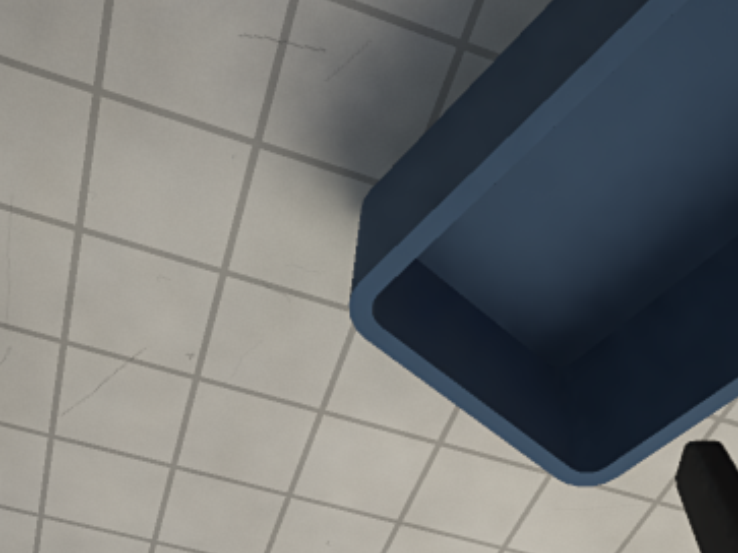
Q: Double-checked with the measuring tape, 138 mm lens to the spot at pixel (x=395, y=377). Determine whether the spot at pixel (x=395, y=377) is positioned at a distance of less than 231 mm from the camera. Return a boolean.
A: true
